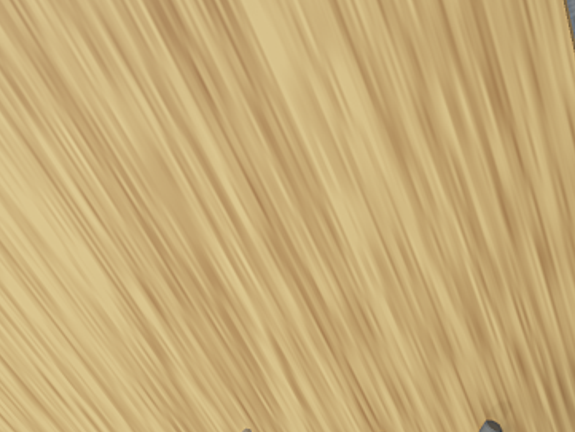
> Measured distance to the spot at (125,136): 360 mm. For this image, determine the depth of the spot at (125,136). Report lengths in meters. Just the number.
0.36
